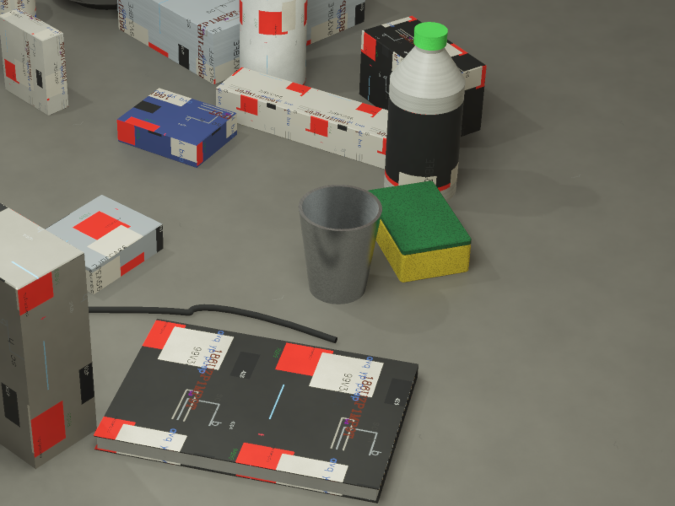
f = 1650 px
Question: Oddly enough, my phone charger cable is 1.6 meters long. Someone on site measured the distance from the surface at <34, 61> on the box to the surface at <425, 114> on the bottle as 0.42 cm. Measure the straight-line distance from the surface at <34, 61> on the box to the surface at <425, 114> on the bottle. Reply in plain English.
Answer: That 0.42 cm doesn't fit this picture. I'd estimate 0.42 meters.

